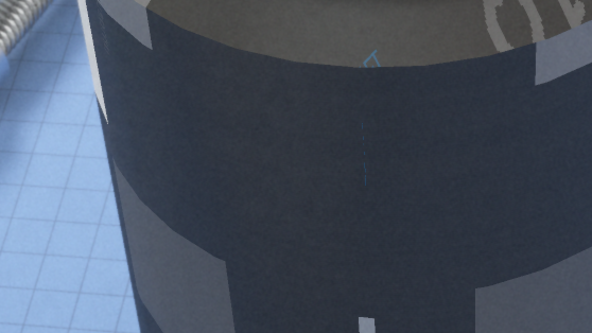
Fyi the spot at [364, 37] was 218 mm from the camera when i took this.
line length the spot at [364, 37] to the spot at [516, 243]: 35 mm
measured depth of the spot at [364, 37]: 218 mm
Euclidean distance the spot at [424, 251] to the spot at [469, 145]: 16 mm
